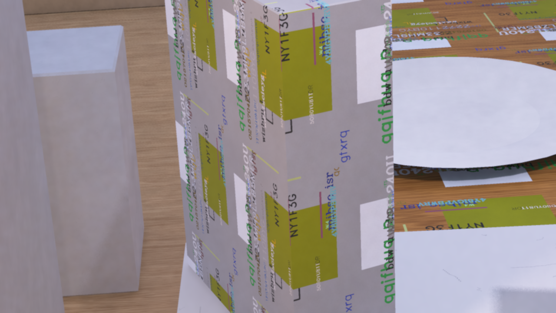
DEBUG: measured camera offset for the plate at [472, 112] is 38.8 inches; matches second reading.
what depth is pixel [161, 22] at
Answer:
That's 125.2 inches.
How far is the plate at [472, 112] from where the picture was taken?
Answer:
The camera is 38.8 inches from the plate at [472, 112].
